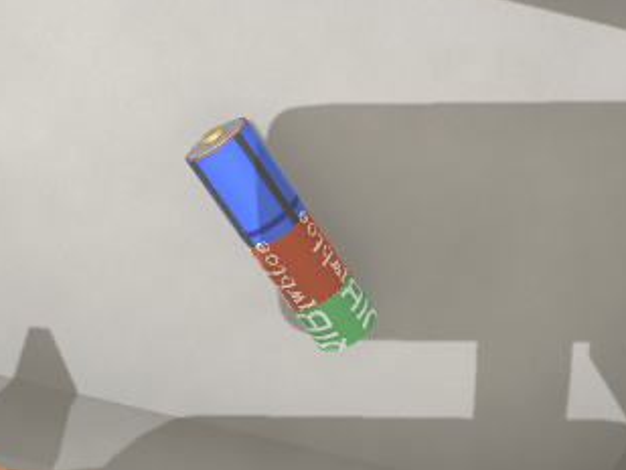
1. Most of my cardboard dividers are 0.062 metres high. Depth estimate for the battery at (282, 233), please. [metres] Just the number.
0.163
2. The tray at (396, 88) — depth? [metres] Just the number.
0.164
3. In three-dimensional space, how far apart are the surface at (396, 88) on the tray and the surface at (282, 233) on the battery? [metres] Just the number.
0.036
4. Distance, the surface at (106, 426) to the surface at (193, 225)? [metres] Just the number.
0.052
